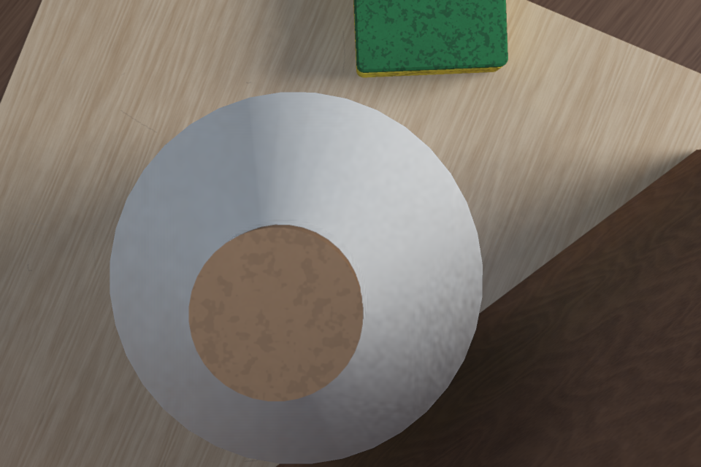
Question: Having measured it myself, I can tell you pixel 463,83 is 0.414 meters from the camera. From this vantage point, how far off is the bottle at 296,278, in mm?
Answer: 168

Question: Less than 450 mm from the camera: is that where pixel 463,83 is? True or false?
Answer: True.

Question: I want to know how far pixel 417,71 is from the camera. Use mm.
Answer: 397

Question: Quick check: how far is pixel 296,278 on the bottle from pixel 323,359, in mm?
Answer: 12

